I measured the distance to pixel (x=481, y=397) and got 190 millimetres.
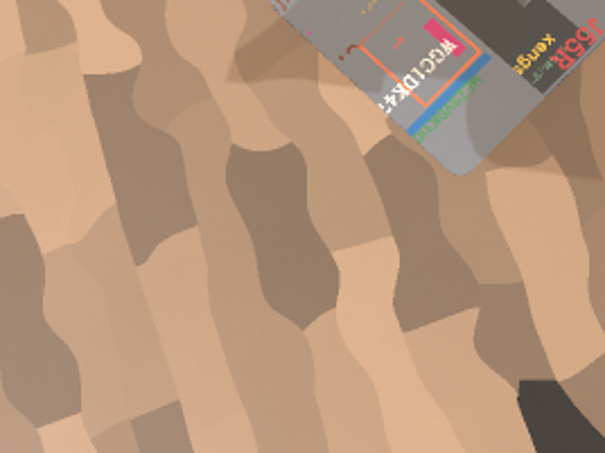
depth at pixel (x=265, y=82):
198 millimetres
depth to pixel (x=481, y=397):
190 millimetres
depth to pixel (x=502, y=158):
193 millimetres
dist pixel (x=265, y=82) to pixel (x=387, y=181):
33 millimetres
